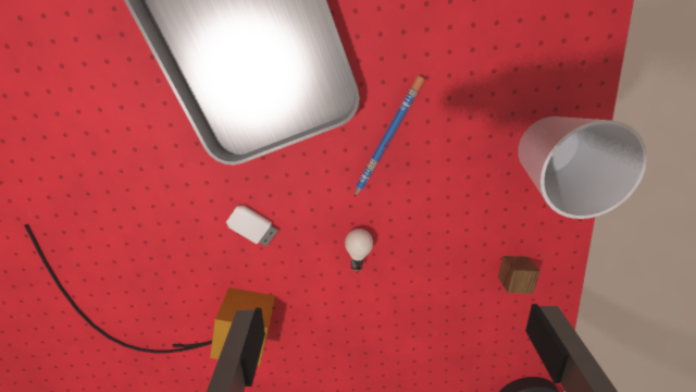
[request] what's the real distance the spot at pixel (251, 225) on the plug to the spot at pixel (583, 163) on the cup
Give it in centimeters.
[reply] approx 34.6 cm
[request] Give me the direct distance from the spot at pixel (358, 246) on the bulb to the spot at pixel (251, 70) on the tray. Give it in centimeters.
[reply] My estimate is 20.3 cm.
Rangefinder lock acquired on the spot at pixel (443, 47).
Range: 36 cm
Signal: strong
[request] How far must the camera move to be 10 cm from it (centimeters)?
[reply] That comes to 26 cm.
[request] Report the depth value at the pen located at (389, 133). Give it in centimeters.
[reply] It's 38.3 cm away.
